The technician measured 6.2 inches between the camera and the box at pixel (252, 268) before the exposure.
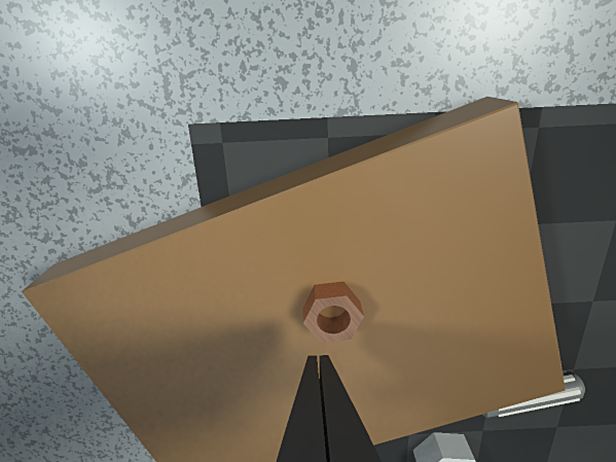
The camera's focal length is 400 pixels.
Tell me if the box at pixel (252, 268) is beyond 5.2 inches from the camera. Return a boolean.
true
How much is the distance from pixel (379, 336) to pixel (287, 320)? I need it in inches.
roughly 1.6 inches
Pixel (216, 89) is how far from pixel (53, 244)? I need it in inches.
roughly 4.1 inches
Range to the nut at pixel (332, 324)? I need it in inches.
roughly 6.4 inches
